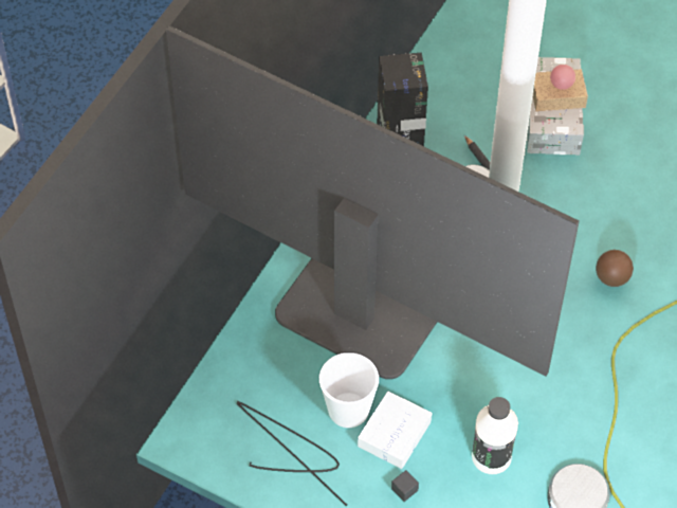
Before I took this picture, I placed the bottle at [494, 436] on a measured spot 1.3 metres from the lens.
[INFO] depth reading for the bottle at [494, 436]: 1.3 metres
